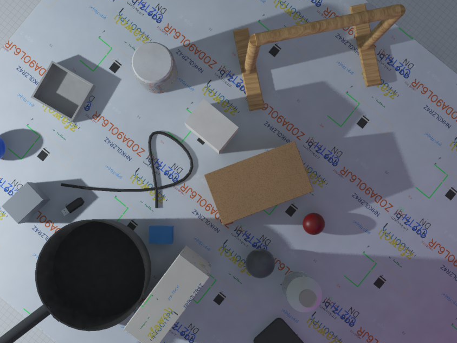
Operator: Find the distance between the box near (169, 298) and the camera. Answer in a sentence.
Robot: It's about 45.5 inches away.
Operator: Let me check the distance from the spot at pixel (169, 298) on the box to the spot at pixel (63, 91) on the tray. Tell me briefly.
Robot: Roughly 19.1 inches in a straight line.
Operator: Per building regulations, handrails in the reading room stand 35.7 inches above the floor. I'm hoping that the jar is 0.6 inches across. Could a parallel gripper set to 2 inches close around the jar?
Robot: nope
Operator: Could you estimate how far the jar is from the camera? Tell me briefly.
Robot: Somewhere near 49.3 inches.
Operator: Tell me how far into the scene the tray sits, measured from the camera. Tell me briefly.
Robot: 54.1 inches or so.
